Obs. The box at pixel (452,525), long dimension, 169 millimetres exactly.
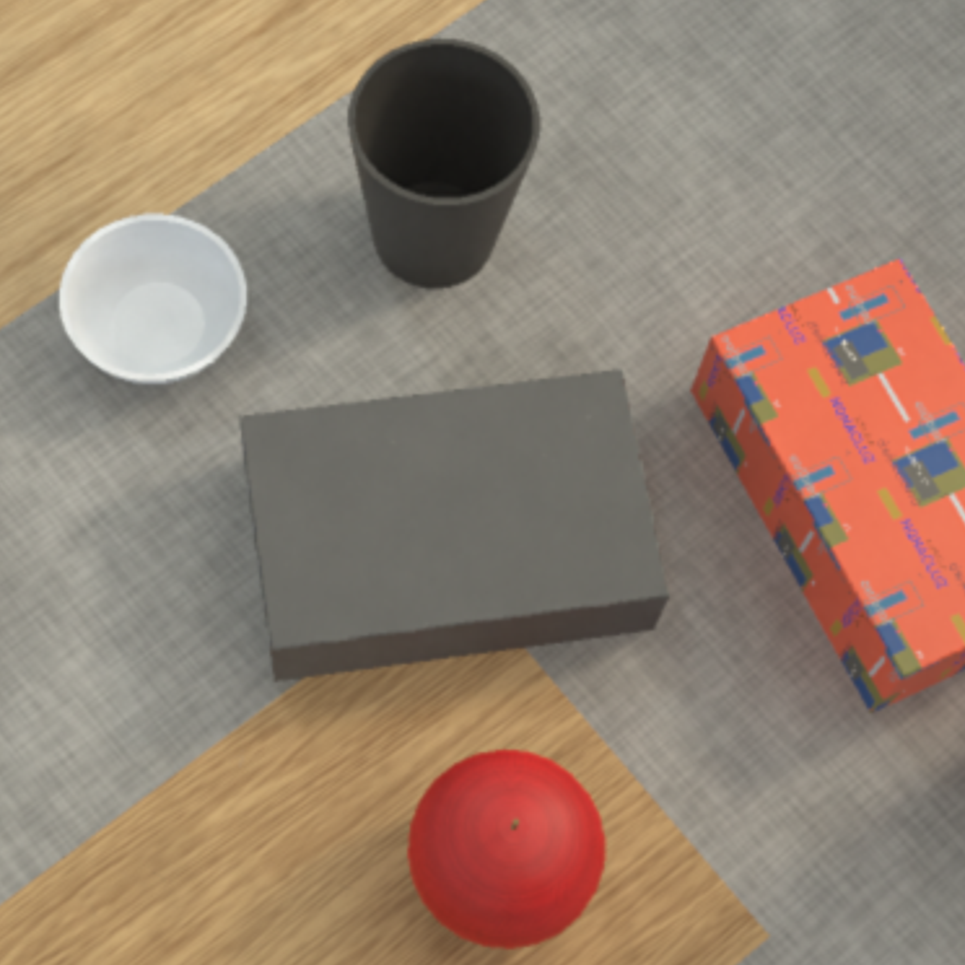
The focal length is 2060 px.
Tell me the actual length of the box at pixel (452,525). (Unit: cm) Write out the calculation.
Actual size = 16.9 cm, as given
No estimate is needed, so the answer is 16.9 cm.
